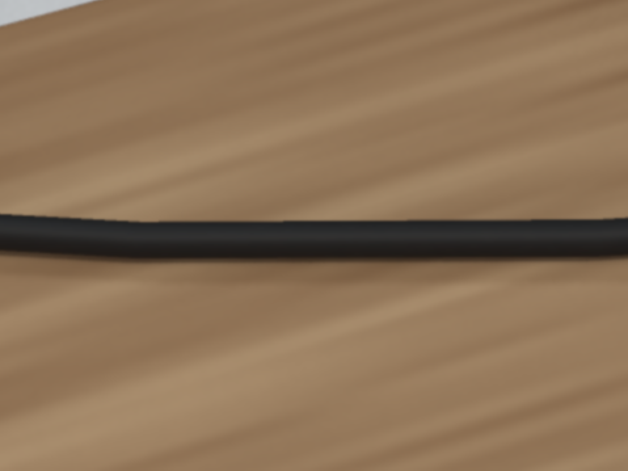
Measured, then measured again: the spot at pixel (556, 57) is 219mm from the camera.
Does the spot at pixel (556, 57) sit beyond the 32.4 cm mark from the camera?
Nope.
